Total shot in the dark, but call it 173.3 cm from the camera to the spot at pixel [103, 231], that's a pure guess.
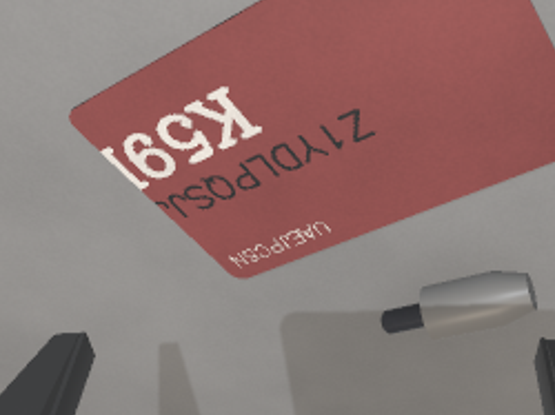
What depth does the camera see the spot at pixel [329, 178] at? 14.4 cm
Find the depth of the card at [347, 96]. 13 cm
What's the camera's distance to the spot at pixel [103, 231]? 16.7 cm
